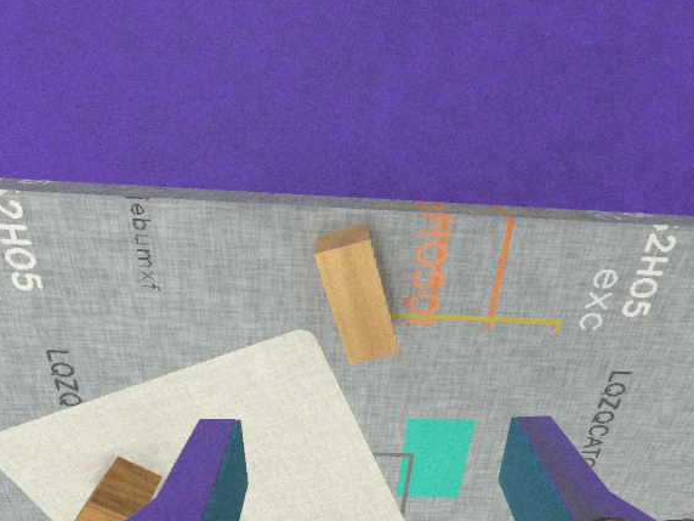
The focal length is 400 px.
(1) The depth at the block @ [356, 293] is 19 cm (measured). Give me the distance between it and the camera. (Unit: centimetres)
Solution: 19 cm
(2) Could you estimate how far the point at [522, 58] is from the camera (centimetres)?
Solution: Approx. 77.5 cm
